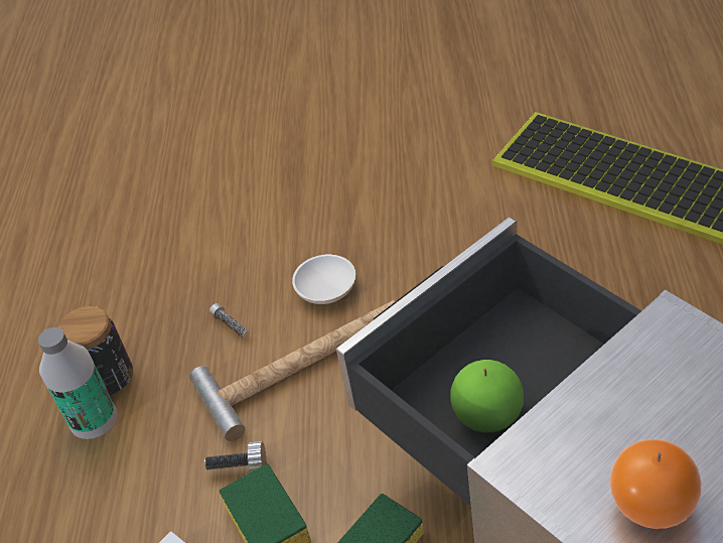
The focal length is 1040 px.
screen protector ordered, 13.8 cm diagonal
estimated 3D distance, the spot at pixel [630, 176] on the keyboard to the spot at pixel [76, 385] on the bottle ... 80.4 cm
